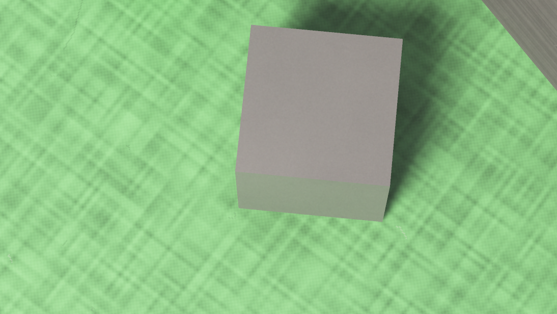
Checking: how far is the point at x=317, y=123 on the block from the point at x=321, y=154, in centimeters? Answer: Close to 1.3 centimeters.
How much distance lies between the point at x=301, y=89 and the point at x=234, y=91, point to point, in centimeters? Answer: That's roughly 6.7 centimeters.
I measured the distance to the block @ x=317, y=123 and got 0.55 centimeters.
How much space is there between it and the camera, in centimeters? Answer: About 74.8 centimeters, going by the photo. Is 0.55 centimeters a typo?
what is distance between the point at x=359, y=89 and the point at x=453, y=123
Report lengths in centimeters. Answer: About 7.2 centimeters, straight-line.
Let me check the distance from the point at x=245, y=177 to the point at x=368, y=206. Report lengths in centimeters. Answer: Around 5.6 centimeters, point to point.
